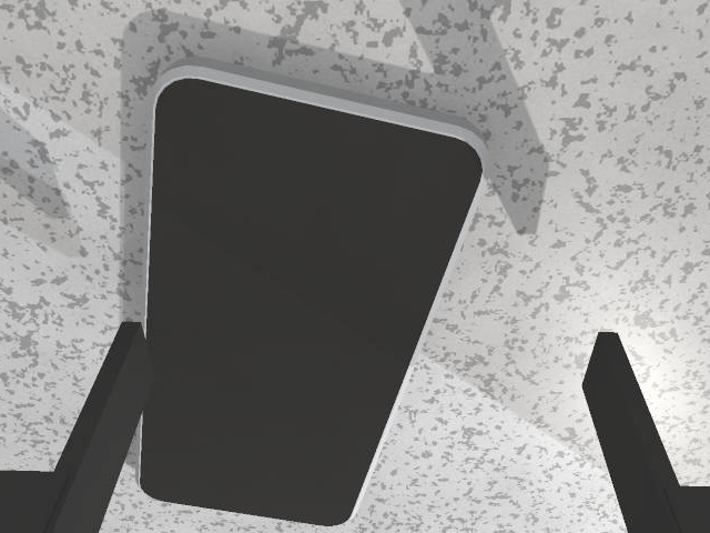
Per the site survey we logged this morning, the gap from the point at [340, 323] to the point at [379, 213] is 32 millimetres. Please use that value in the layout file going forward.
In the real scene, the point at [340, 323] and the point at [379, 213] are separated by 32 millimetres, point to point.
